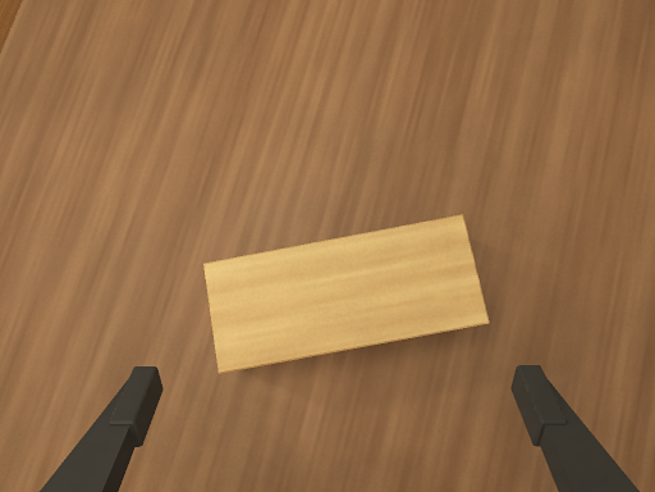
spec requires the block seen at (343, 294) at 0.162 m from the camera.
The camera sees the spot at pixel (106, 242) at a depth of 0.177 m.
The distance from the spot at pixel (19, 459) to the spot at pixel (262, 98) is 0.149 m.
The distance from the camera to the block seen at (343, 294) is 0.145 m.
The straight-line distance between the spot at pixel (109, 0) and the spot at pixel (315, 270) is 0.141 m.
